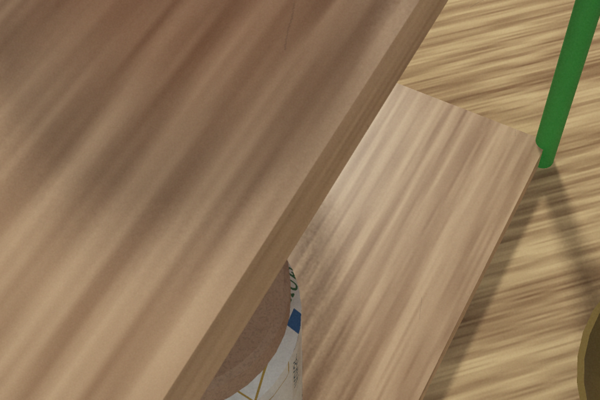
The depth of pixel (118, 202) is 170 mm.
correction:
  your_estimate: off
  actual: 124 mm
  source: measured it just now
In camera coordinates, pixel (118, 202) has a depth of 124 mm.
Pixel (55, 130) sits 130 mm from the camera.
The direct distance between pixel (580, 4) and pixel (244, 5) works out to 225 mm.
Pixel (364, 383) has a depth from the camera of 349 mm.
